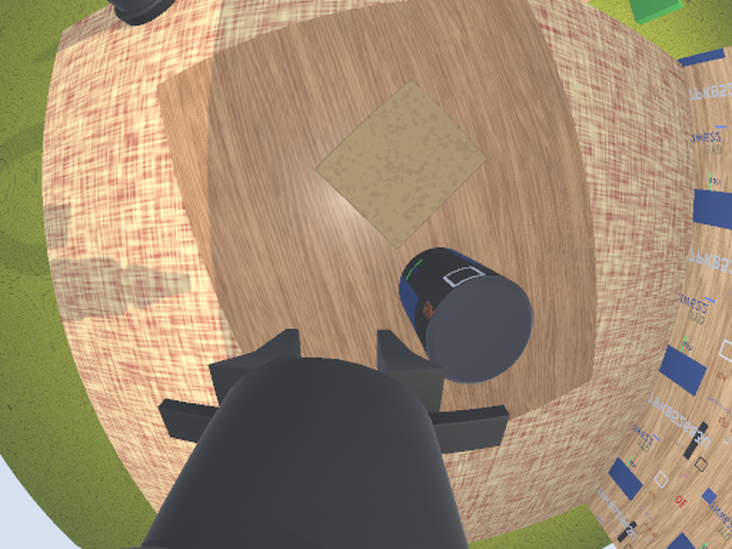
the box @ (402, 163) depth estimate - 0.16 metres
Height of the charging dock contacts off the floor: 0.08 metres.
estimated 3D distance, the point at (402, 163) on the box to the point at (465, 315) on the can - 0.09 metres
